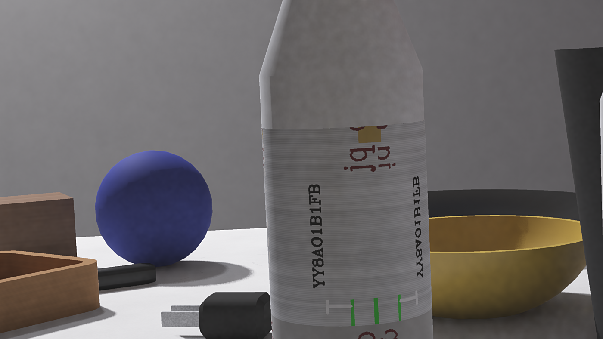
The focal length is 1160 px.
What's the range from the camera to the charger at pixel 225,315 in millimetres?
roughly 468 millimeters
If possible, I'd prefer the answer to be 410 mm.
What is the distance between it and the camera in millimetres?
roughly 468 millimeters
